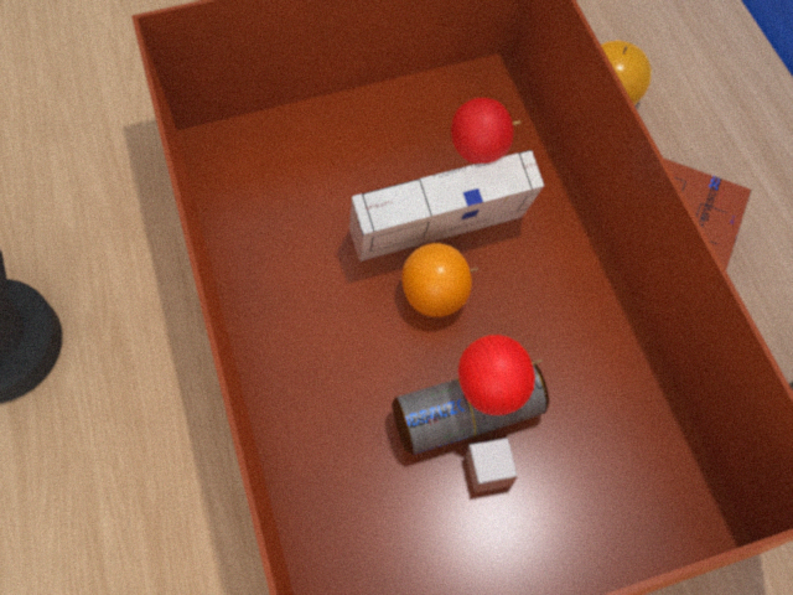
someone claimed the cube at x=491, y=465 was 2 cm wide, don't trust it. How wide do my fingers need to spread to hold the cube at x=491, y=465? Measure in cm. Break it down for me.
Distance: about 72.5 cm
Edge pixels: (469, 470), (513, 460)
Size in the image = sqrt((513 - 469)^2 + (470 - 460)^2) = 45 px
Focal length: about 840 px
True size = distance * size in the image / focal length = 72.5 * 45 / 840 = 3.9 cm
